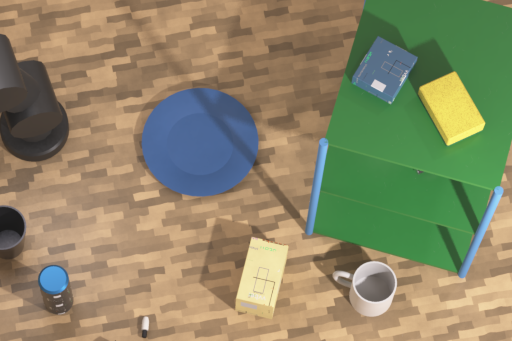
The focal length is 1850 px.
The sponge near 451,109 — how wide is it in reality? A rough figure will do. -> About 7 cm across.
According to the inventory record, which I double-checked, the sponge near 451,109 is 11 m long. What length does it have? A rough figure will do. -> I think there's been a mix-up: it looks like 11 cm, not 11 m.
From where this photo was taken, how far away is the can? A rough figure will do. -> Looks like 316 cm.
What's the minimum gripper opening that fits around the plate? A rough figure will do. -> It measures about 21 cm.
